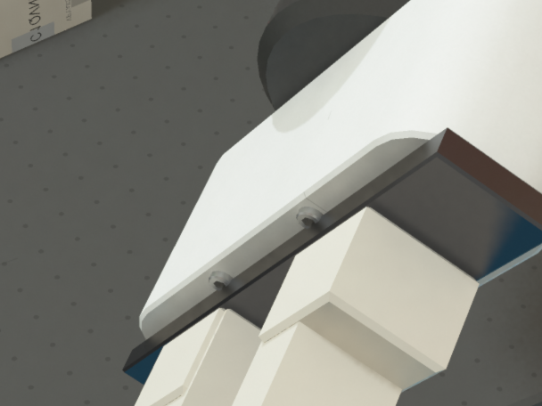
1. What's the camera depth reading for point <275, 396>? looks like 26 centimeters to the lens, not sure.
31.5 centimeters
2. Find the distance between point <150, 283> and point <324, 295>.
31 centimeters
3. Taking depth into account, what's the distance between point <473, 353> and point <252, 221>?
25.9 centimeters
